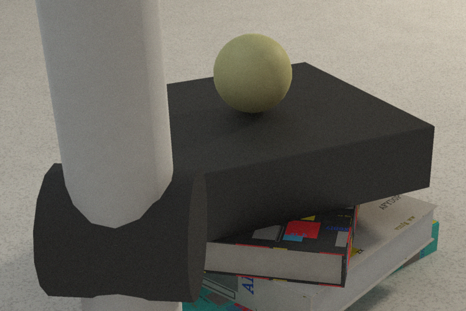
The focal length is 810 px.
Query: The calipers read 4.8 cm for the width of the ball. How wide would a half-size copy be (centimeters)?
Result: 2.4 cm
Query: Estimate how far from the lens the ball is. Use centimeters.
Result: 48.2 cm
